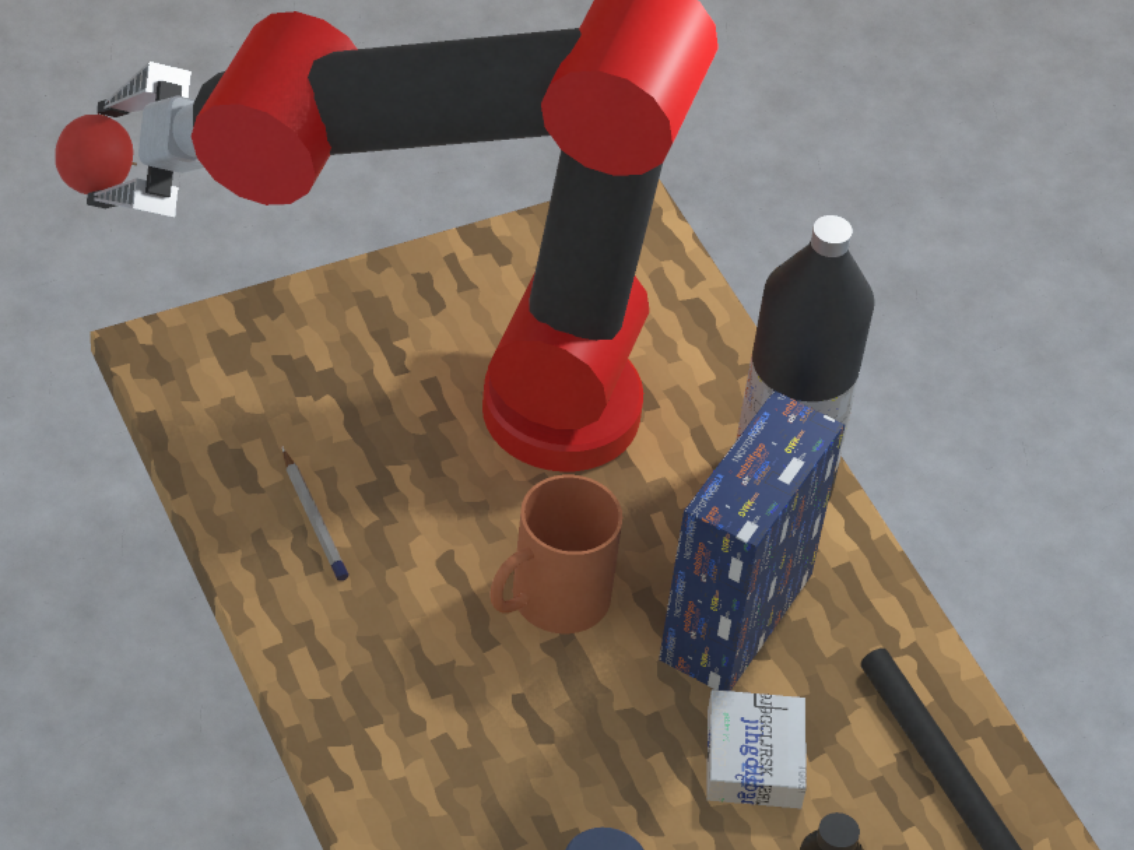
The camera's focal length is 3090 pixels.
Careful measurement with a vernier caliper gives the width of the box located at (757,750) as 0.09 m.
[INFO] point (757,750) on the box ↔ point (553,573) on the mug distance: 0.25 m
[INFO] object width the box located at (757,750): 0.09 m
